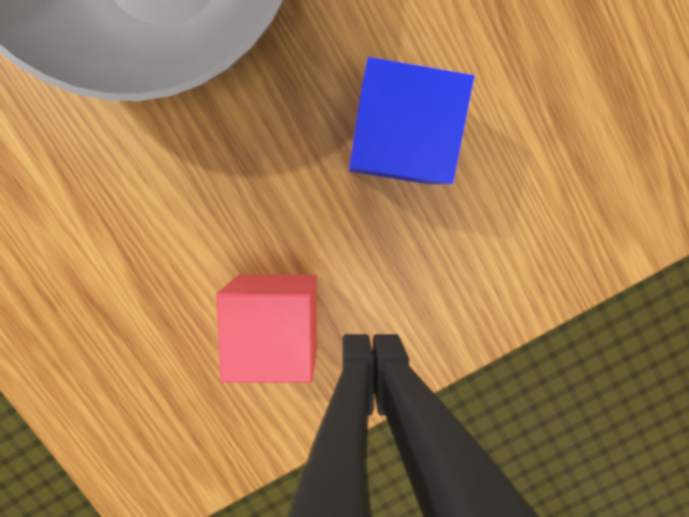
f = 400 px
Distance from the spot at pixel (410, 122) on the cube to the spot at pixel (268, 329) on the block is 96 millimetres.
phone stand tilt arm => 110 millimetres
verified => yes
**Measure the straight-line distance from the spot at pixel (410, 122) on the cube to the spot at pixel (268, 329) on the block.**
96 millimetres

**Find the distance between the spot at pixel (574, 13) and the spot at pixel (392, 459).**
813 millimetres

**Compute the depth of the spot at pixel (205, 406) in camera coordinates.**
208 millimetres

